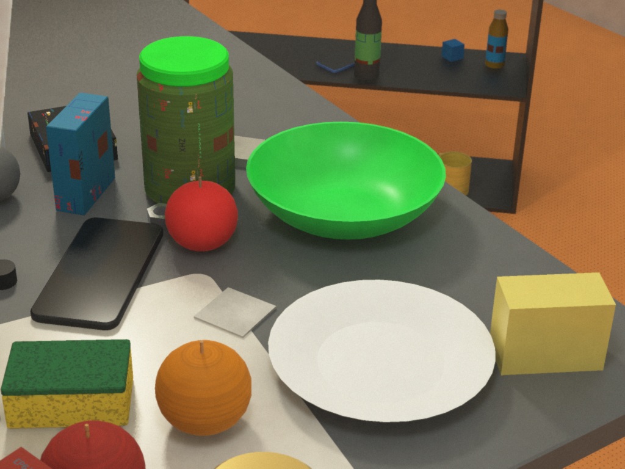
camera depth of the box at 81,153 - 109.3 cm
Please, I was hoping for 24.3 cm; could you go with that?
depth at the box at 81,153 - 109.3 cm
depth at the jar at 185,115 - 107.1 cm
